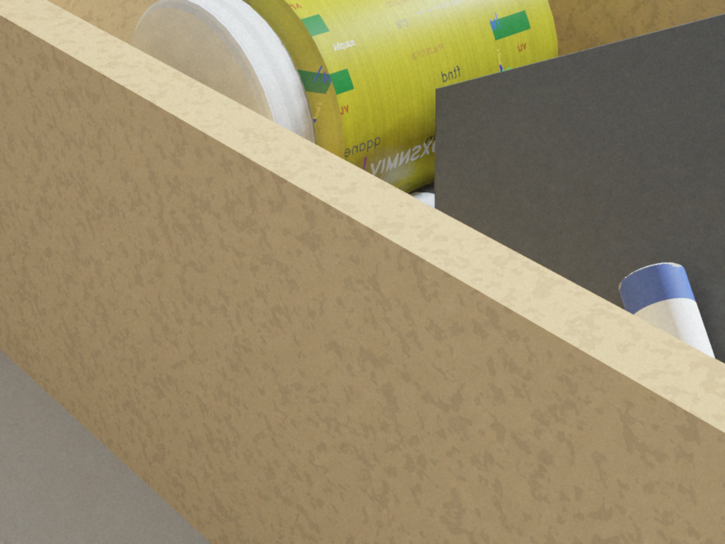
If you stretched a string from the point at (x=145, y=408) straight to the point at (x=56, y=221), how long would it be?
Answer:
5cm
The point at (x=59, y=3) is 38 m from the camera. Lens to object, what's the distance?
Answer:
I think there's been a mix-up: it looks like 38cm, not 38 m.
